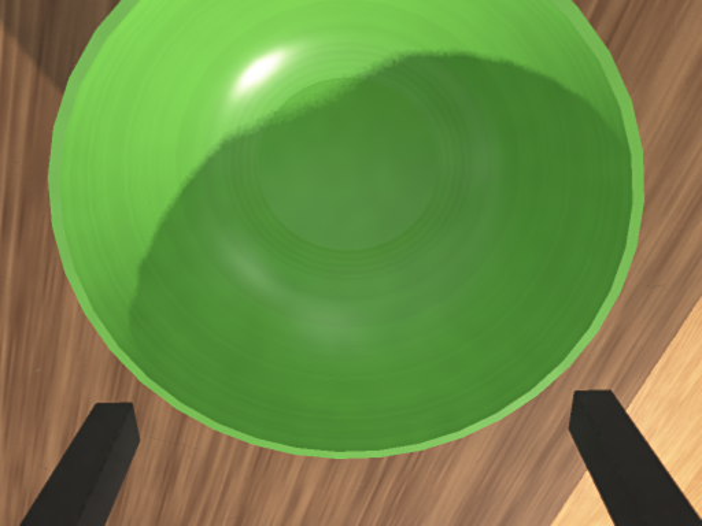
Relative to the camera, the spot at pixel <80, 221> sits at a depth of 0.185 metres.
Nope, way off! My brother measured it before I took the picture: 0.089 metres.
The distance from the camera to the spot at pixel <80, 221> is 0.089 metres.
